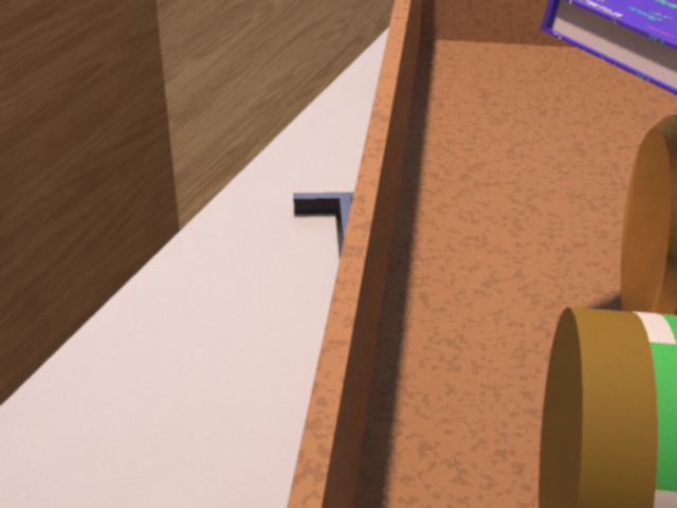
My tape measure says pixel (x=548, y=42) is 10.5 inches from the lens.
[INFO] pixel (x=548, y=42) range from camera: 10.5 inches
